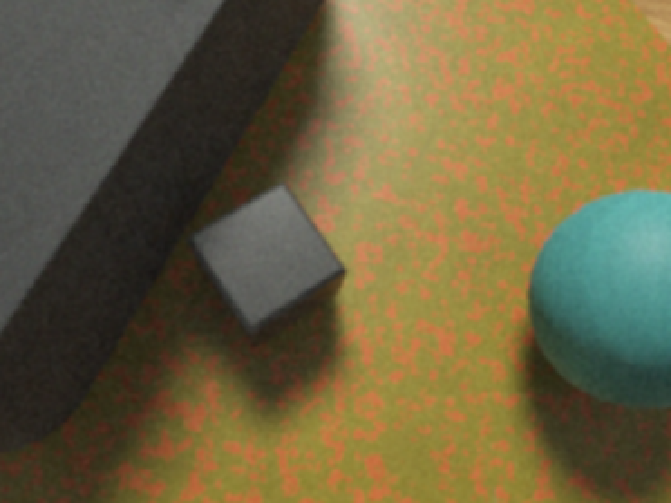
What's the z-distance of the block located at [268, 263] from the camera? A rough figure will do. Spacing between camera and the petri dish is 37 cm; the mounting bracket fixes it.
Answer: Measured from the camera, the block located at [268, 263] is 11 cm away.
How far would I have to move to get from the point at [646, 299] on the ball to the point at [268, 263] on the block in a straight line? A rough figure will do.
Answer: The distance from the point at [646, 299] on the ball to the point at [268, 263] on the block is 7 cm.
